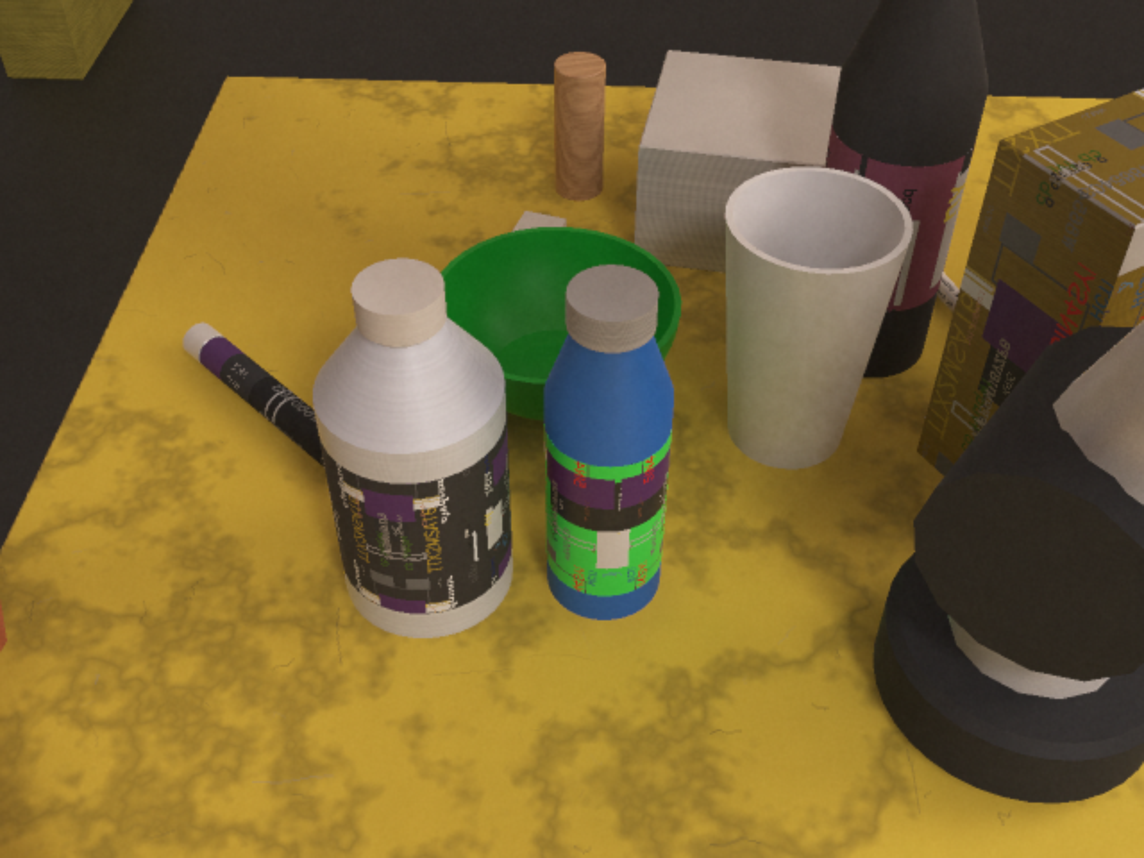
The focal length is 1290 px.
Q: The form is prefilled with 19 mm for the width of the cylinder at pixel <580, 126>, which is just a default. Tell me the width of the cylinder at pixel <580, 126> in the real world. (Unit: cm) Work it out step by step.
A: Distance from the camera: about 68.1 cm
Edges: (555, 126), (603, 126)
Size in pixels = 603 - 555 = 48 px
Real size = distance from the camera * size in pixels / focal length = 68.1 * 48 / 1290 = 2.5 cm
